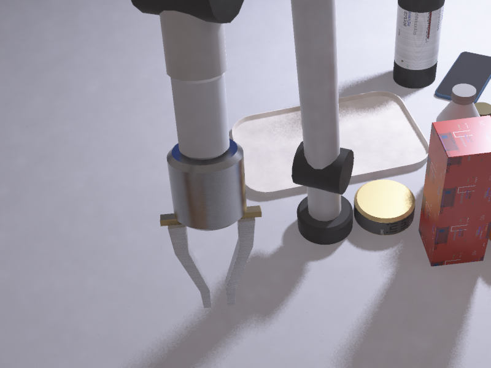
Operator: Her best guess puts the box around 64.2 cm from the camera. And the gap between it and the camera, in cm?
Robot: 70.9 cm
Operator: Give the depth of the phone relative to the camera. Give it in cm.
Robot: 109.1 cm
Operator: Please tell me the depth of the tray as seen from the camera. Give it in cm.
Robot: 101.7 cm
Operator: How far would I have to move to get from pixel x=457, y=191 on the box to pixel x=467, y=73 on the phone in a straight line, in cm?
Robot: 46 cm
